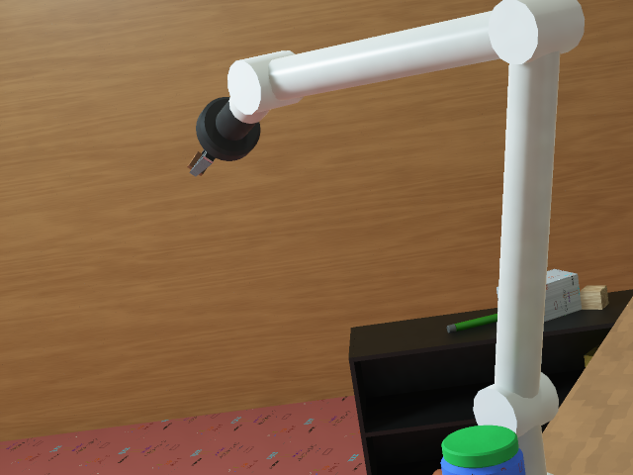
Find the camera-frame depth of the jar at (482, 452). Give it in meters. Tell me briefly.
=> 1.2m or so.
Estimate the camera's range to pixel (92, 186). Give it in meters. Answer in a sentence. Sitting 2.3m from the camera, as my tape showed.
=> That's given as 2.3m.
